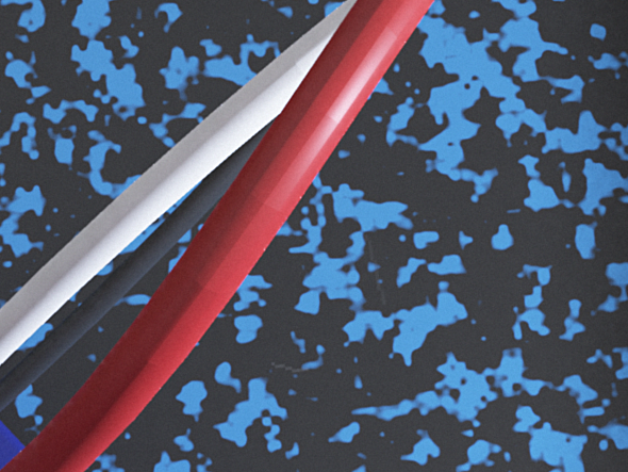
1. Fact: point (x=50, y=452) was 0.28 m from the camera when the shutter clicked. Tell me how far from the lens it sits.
0.28 m
